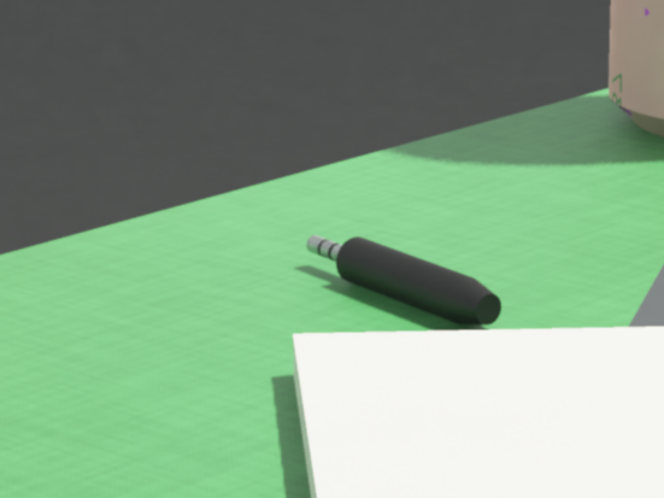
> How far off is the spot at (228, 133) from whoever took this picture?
138.6 in
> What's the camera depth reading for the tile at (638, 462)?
16 in
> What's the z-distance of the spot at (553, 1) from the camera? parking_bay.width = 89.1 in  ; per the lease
173.2 in
